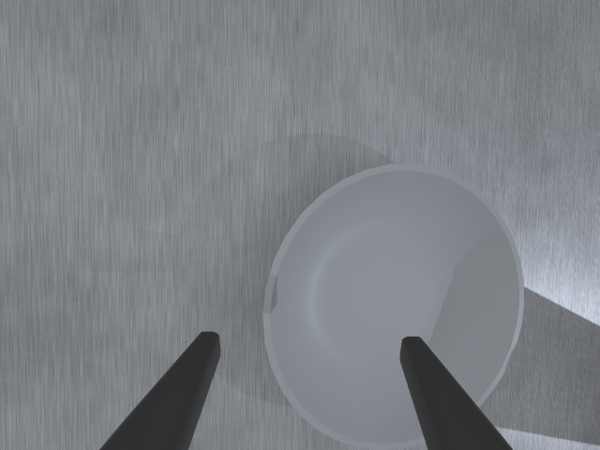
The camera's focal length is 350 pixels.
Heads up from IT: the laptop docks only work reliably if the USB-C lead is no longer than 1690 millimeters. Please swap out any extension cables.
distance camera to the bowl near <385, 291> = 180 millimeters
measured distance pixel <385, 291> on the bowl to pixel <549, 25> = 182 millimeters
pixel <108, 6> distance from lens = 148 millimeters
